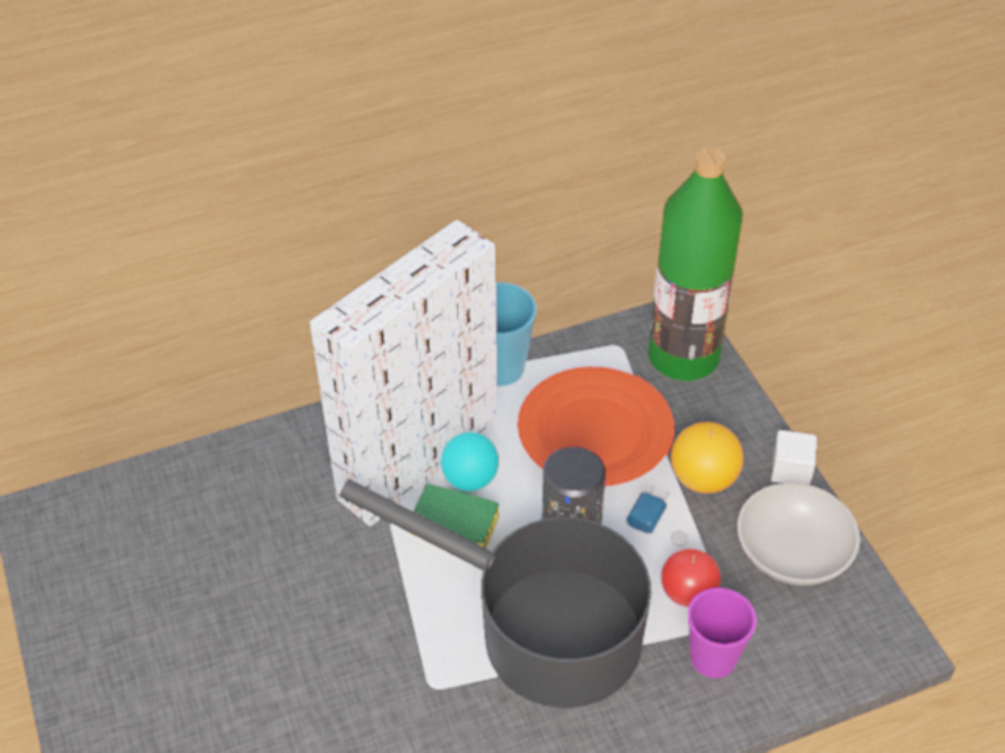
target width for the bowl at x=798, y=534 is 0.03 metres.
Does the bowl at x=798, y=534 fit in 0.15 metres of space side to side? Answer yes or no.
yes

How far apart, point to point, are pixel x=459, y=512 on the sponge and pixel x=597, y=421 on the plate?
About 0.22 metres.

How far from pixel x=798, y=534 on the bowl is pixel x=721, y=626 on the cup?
Straight line: 0.16 metres.

